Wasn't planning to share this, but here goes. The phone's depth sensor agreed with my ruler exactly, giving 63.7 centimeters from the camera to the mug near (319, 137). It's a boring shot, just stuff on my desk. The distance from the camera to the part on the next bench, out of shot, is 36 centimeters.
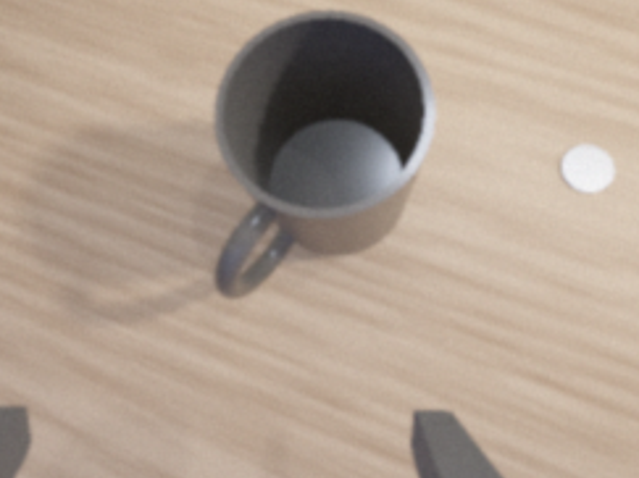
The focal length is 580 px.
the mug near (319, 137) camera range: 63.7 centimeters
